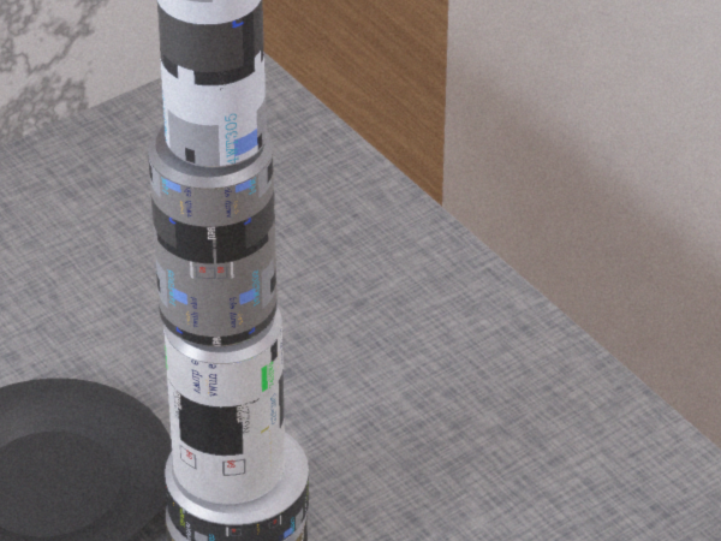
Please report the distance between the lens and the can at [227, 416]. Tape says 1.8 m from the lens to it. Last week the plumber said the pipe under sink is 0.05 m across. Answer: That's 1.8 m.
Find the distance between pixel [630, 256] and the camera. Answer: It's 2.53 m away.
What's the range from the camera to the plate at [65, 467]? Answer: The depth is 2.01 m.
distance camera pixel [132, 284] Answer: 2.18 m.
